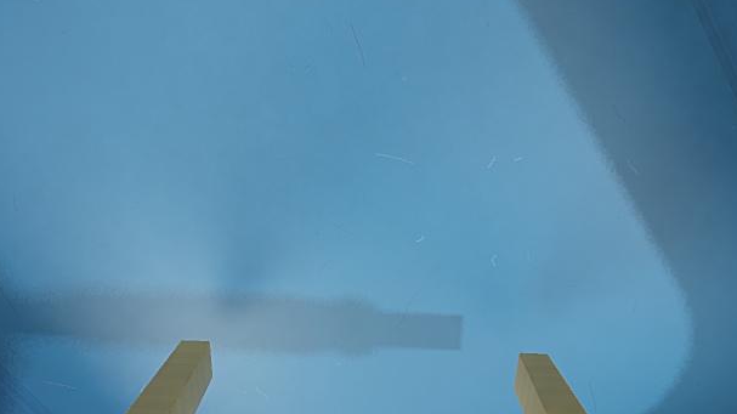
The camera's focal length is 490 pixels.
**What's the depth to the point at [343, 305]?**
13.2 cm.

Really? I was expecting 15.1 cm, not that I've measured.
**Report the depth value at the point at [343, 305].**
13.2 cm.

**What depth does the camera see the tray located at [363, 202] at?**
12.3 cm.

